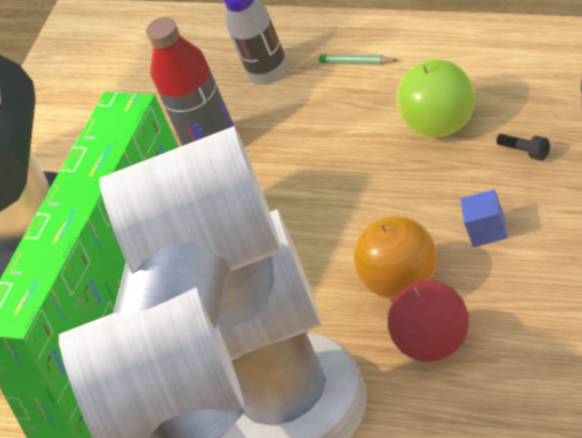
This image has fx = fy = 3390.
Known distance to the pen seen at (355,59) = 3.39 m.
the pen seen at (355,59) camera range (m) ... 3.39
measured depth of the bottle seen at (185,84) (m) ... 3.28
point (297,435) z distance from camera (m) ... 3.02
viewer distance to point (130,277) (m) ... 2.73
